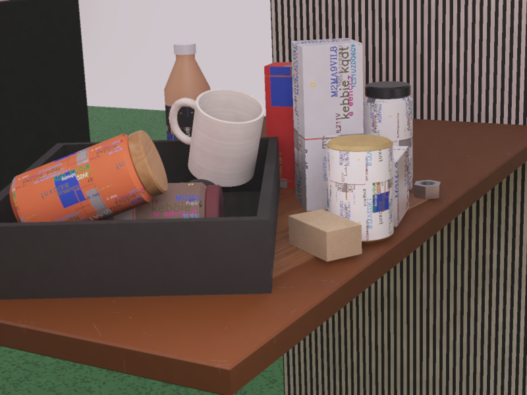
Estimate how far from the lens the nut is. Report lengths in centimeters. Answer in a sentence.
The depth is 125.8 cm.
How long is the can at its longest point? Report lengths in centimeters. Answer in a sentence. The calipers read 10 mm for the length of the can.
It looks closer to 10.4 cm, so I'd double-check that 10 mm.
